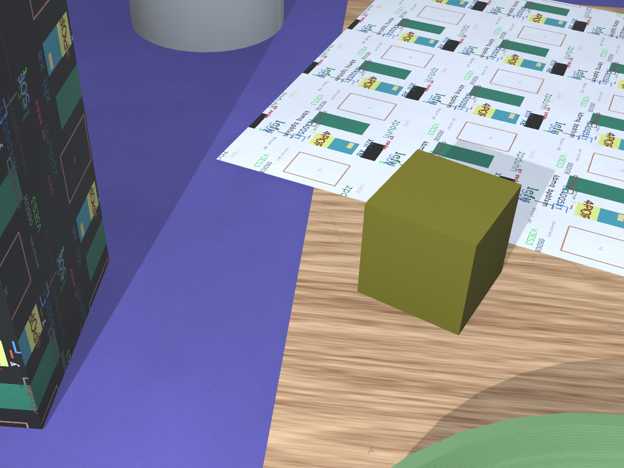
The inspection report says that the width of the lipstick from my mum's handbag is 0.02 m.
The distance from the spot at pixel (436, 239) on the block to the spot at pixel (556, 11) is 0.245 m.
